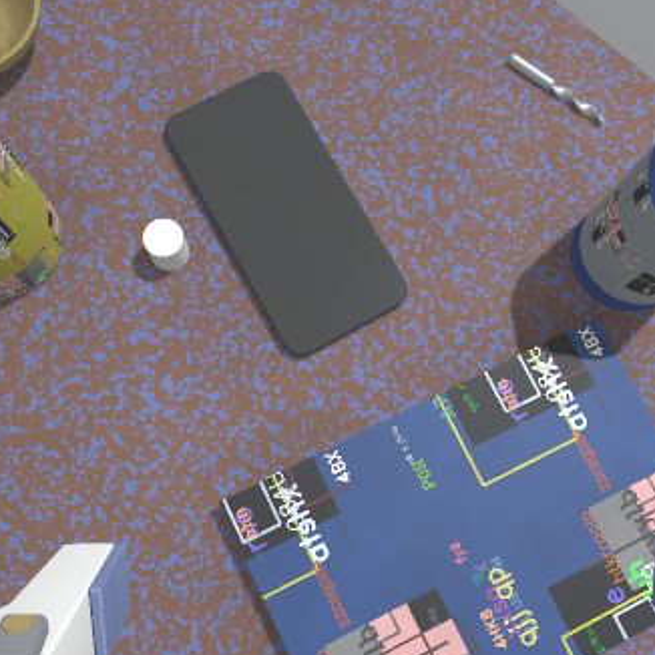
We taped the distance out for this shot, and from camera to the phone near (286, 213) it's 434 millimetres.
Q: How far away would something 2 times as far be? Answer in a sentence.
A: That would be 868 millimetres.
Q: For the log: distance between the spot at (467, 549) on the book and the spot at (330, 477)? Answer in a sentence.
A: It comes to 78 millimetres.
